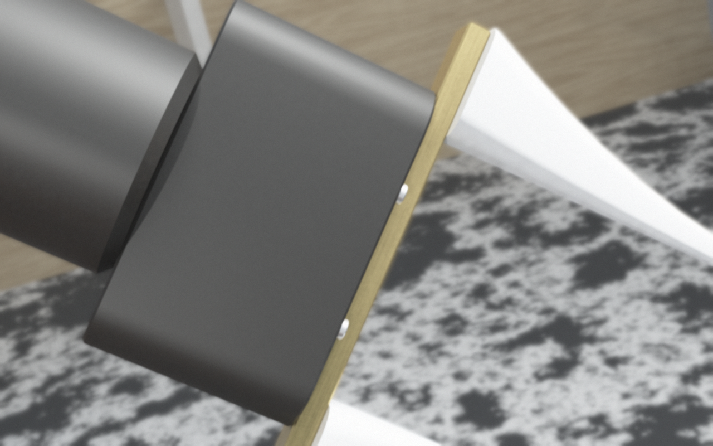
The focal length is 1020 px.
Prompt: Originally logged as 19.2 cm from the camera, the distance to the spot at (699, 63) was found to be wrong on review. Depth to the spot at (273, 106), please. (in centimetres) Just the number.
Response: 22.9

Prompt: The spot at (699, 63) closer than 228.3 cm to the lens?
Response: No

